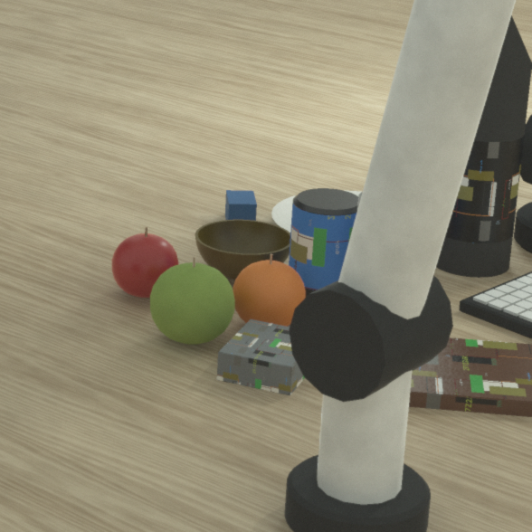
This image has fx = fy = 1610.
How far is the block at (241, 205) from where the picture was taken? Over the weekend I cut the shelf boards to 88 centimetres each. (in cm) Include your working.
Actual size ~ 3.6 cm
Opposite edges: (225, 204), (256, 205)
Size in the image = sqrt((256 - 225)**2 + (205 - 204)**2) = 31 px
Depth = focal length * actual size / size in the image = 1610 * 3.6 / 31 = 187.0 cm
